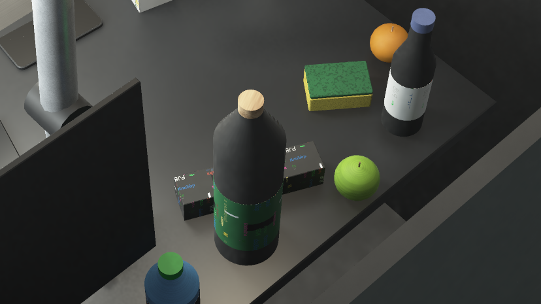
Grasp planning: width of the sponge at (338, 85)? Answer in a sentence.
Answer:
It's about 7 cm across.
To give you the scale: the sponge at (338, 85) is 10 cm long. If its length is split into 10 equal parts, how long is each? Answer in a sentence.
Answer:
Going by the figure you gave, it's 1 cm.
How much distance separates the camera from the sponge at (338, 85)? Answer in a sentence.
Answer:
The camera is 169 cm from the sponge at (338, 85).
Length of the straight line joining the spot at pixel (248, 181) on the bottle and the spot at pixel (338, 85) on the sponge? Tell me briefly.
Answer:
37 cm
